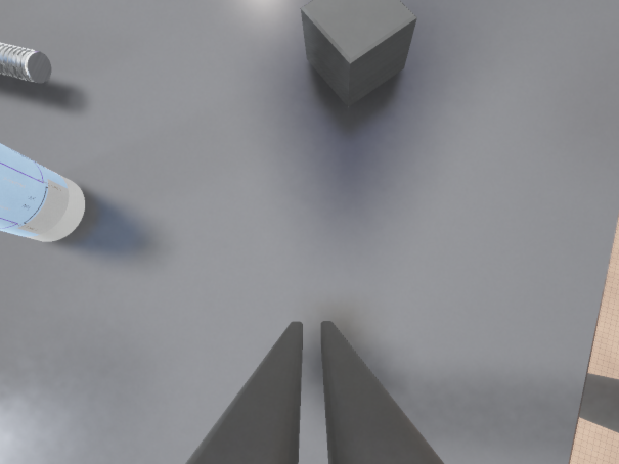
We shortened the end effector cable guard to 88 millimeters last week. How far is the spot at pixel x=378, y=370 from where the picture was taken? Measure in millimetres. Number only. 207
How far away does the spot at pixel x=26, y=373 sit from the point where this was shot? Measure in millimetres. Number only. 221
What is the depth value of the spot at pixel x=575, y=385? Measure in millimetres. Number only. 198
